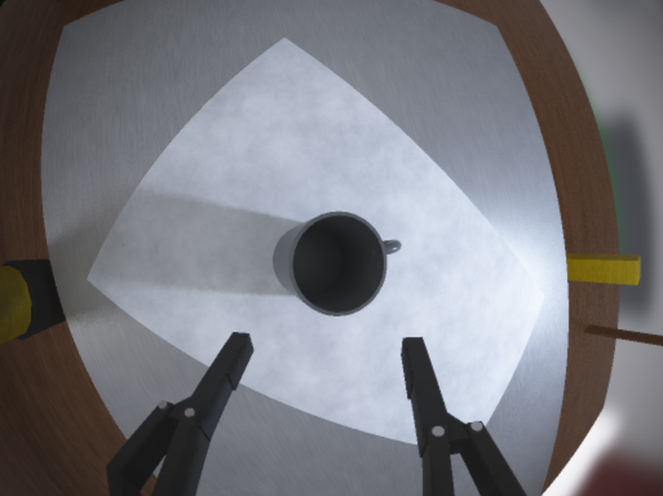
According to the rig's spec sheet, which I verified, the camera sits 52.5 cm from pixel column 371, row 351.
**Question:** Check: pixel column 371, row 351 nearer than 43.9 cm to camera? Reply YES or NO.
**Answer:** NO.

